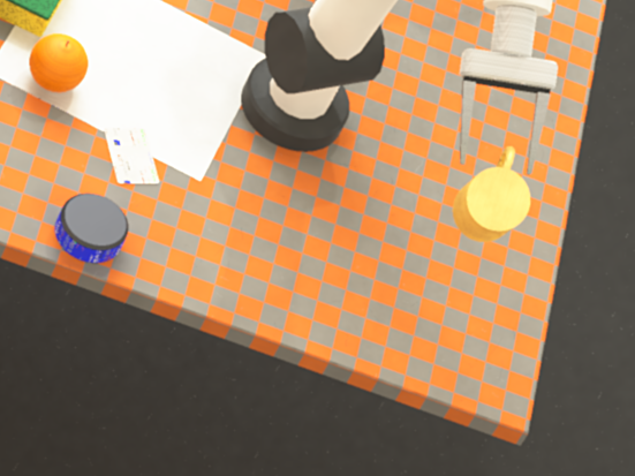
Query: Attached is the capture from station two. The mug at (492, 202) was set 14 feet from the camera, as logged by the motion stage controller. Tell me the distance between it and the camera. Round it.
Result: 14 feet
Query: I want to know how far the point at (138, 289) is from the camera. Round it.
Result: 15 feet
